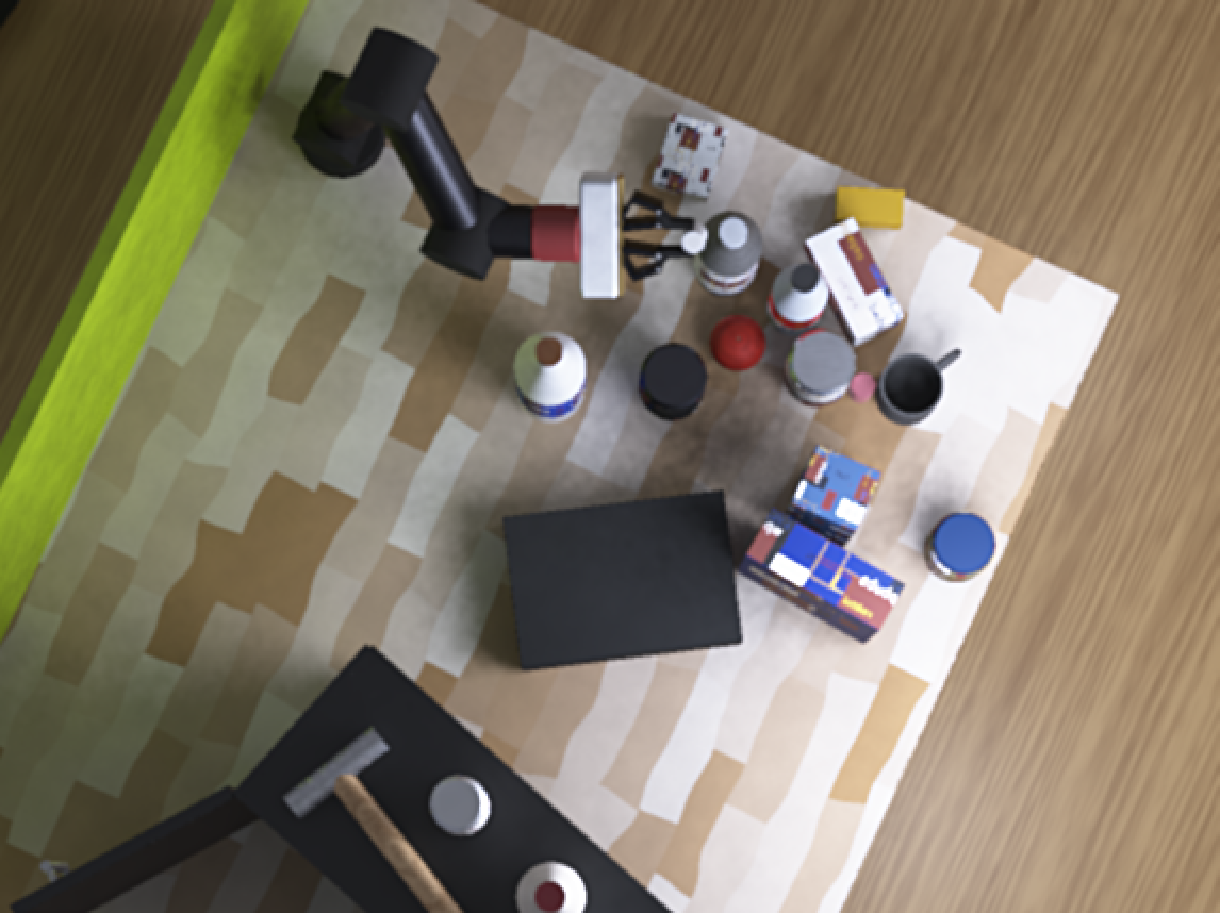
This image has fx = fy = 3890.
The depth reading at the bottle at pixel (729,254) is 4.22 meters.
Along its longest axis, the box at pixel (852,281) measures 0.13 meters.
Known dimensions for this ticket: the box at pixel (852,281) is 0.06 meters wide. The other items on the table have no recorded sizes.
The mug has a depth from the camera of 4.26 meters.
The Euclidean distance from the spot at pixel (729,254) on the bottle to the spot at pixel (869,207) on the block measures 0.23 meters.
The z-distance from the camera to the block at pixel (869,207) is 4.25 meters.
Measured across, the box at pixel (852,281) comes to 0.06 meters.
